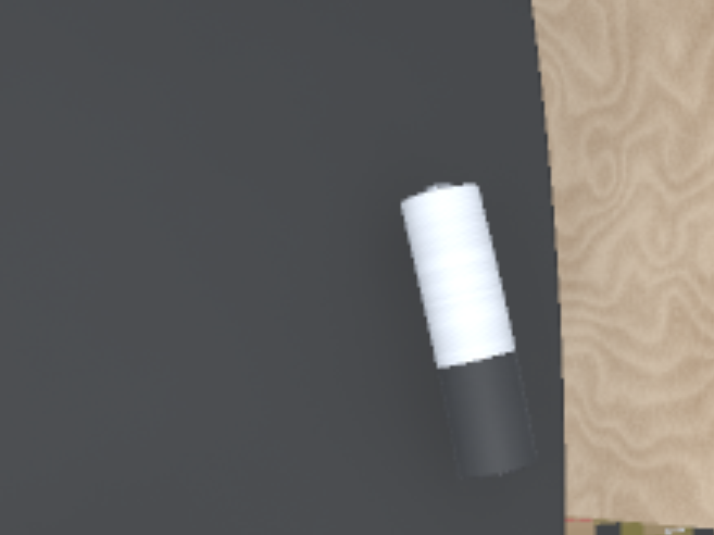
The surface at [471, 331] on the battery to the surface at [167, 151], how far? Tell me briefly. About 2.4 in apart.
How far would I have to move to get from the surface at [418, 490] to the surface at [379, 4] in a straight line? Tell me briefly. ~3.6 in
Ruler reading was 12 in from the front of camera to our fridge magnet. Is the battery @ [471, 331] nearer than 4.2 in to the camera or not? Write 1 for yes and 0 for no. 0
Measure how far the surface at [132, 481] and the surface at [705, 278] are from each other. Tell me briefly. About 16.7 in, straight-line.
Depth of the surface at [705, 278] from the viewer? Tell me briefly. 20.2 in, roughly.
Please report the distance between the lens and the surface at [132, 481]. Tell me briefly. Roughly 6.1 in.
